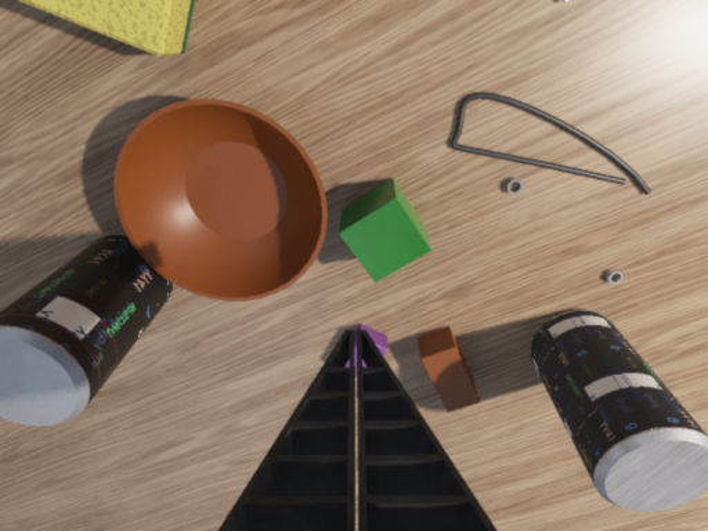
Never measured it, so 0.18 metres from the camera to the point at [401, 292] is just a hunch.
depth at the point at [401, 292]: 0.34 metres
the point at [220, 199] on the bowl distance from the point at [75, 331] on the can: 0.12 metres
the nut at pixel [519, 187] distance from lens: 0.3 metres
